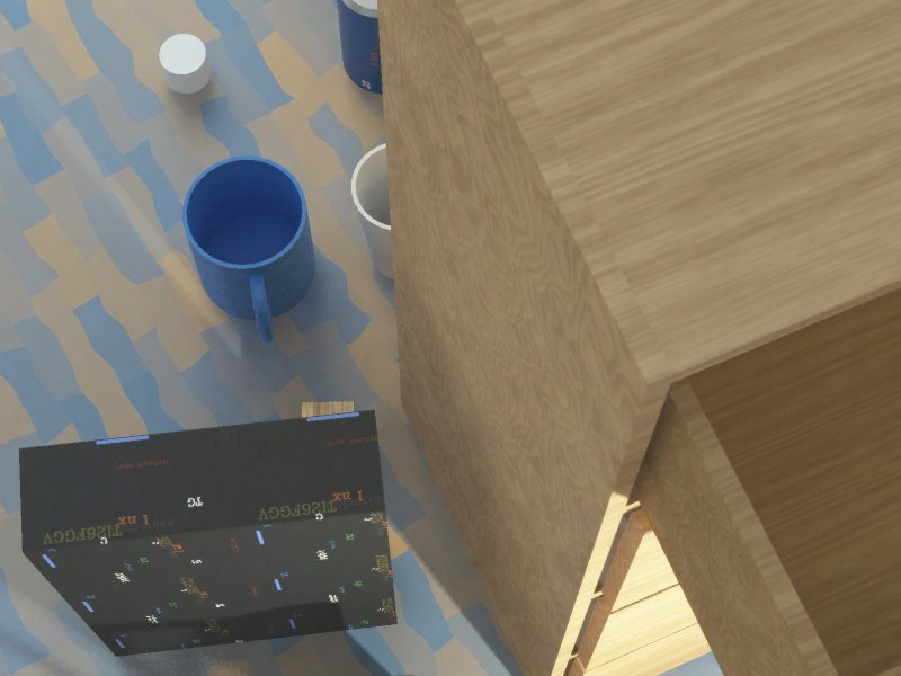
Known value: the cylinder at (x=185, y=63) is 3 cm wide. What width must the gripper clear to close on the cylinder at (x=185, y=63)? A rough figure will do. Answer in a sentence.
Measured across, the cylinder at (x=185, y=63) comes to 3 cm.
